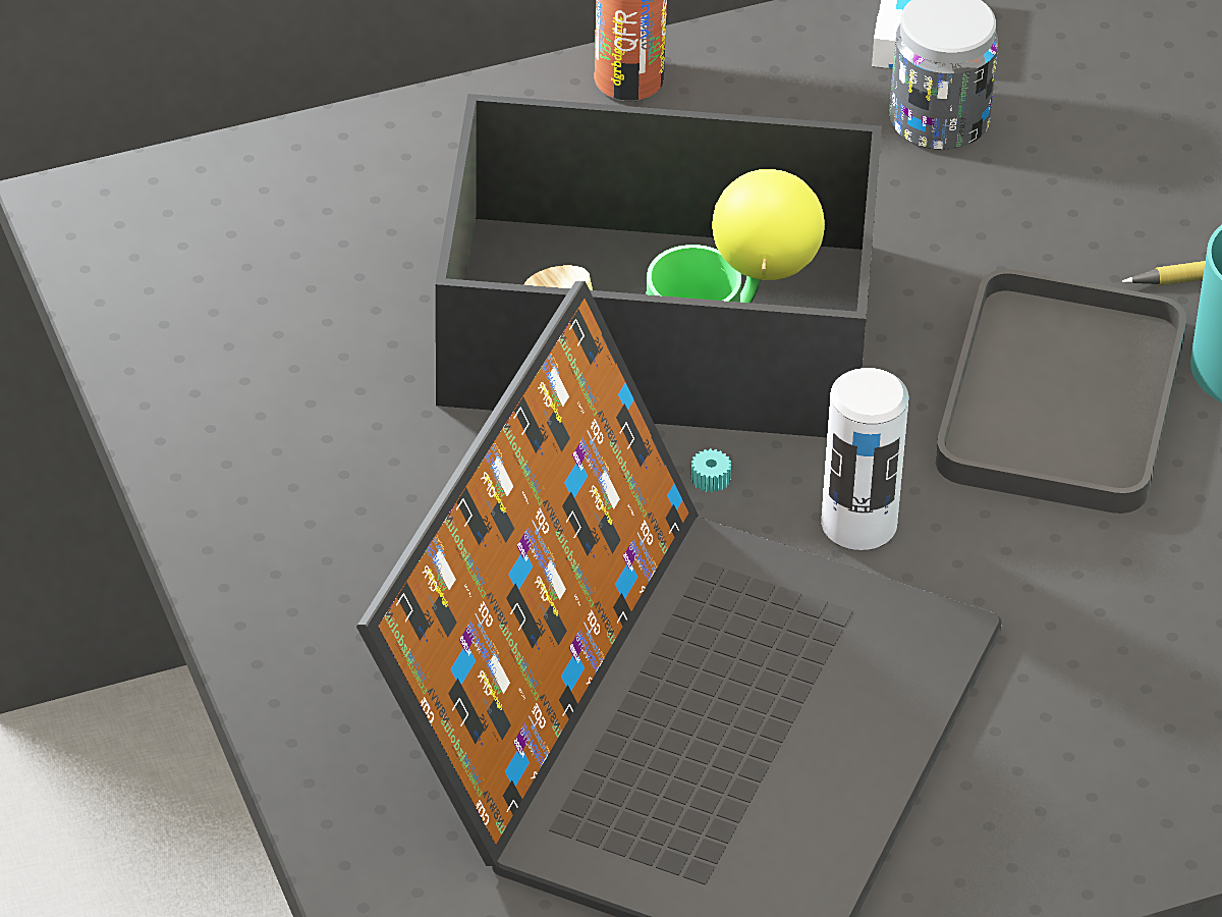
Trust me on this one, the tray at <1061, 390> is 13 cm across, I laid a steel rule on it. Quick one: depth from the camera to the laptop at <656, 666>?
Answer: ~278 cm
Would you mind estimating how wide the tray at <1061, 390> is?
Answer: 13 cm
